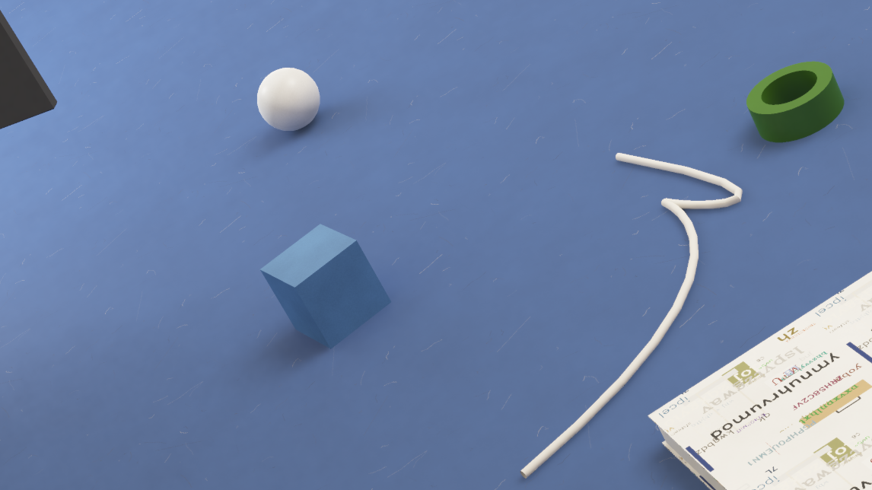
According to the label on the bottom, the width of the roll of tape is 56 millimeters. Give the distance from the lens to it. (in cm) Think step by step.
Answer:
Physical span = 5.6 cm (from the question)
Edge pixels: (753, 119), (837, 84)
Apparent span = √((837 - 753)² + (119 - 84)²) = 91 px
Focal length ≈ 2220 px
Depth = focal length · physical span / apparent span = 2220 · 5.6 / 91 = 136.6 cm
